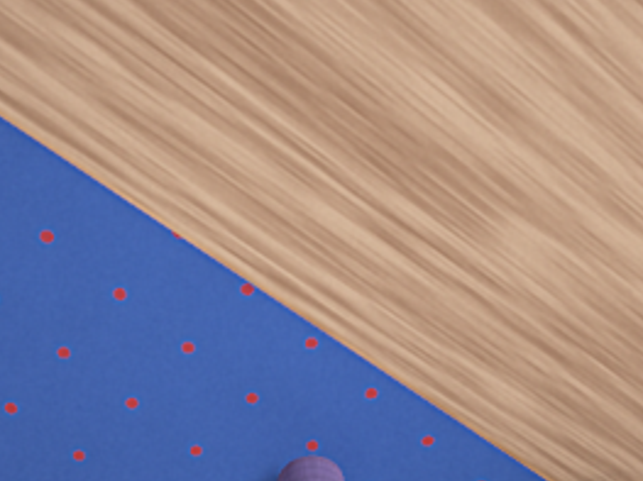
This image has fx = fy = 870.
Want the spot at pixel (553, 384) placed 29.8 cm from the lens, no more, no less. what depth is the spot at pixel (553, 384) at Around 23.4 cm.
